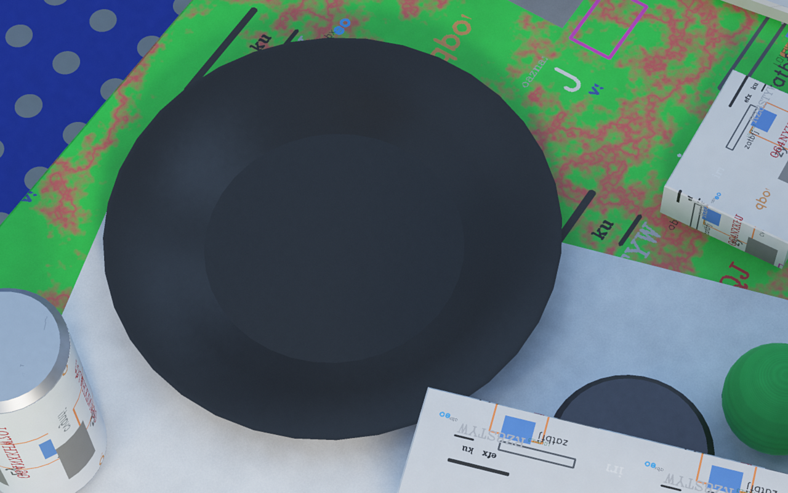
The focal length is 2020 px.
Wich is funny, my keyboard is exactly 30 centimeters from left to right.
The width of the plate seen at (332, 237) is 25 centimeters.
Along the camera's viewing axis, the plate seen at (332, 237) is 111 centimeters out.
